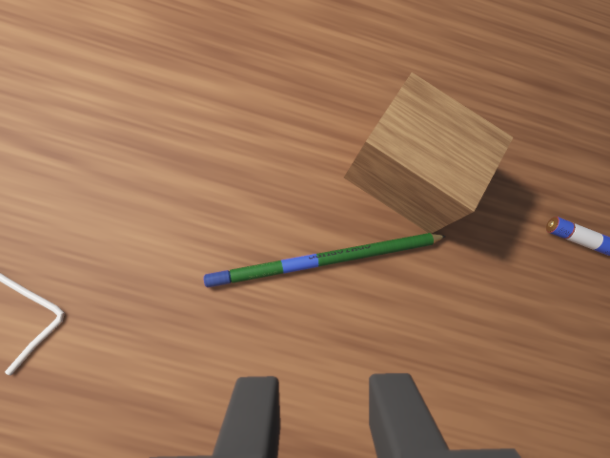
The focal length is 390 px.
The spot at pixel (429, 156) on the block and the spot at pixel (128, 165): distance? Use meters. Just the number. 0.16
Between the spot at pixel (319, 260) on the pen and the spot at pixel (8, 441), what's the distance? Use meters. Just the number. 0.167
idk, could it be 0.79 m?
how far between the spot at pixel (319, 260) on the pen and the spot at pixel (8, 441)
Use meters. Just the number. 0.167
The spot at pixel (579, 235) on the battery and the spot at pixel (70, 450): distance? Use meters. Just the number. 0.292
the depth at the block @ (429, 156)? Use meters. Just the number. 0.188
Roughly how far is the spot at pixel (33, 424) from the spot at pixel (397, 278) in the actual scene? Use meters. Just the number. 0.193
